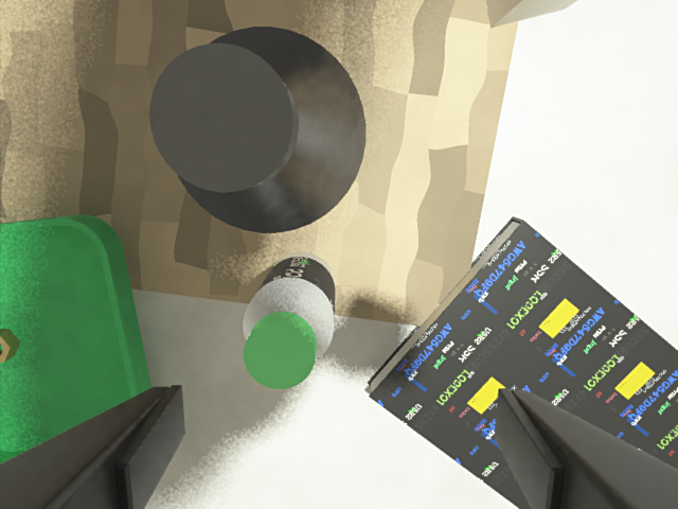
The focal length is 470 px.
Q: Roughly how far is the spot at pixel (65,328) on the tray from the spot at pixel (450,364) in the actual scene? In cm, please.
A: 25.2
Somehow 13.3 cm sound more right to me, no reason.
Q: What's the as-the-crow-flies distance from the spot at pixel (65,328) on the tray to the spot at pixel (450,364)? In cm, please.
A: 25.2
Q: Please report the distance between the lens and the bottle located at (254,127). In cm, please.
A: 9.8
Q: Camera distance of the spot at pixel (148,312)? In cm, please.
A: 31.3
